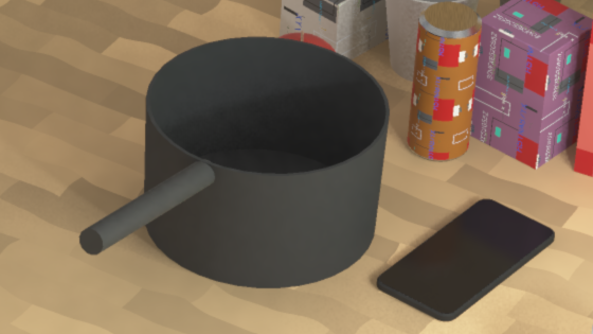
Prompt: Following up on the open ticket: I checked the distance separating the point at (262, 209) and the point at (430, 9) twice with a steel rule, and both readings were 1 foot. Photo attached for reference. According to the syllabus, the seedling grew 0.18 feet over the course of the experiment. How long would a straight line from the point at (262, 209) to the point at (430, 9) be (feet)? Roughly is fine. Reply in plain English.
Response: 1 foot

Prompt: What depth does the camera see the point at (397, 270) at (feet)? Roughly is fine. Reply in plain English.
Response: 12 feet.

